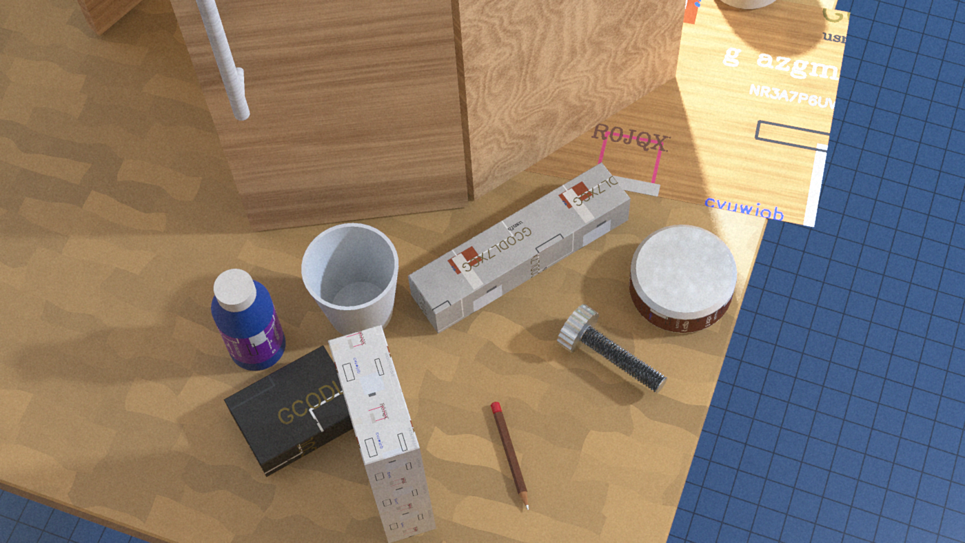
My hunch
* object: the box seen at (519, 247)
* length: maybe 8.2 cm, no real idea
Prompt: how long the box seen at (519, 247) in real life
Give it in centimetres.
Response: 19.3 cm

